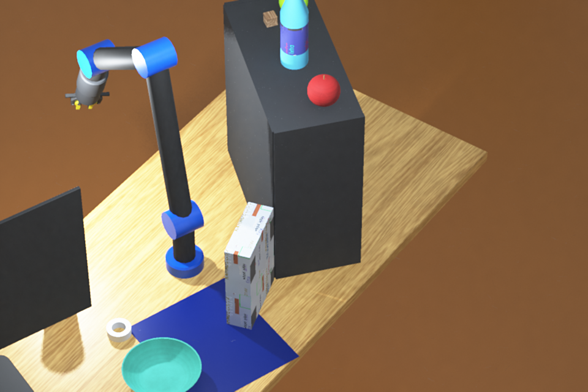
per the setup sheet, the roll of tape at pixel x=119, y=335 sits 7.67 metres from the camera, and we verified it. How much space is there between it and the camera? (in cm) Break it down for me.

Distance from the camera ≈ 767.0 cm (given)
There's nothing to calculate: the depth is 767.0 cm.
